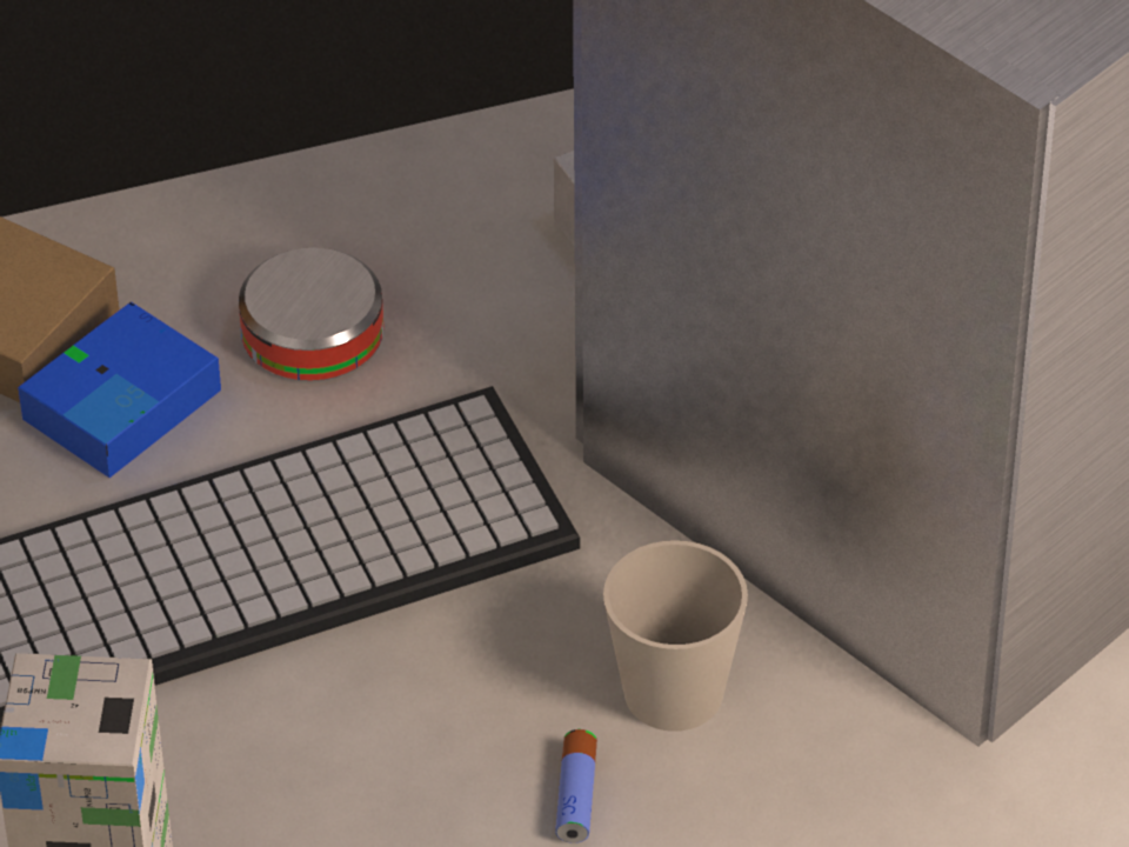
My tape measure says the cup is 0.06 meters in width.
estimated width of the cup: 0.06 meters
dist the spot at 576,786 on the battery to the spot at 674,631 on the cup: 0.1 meters
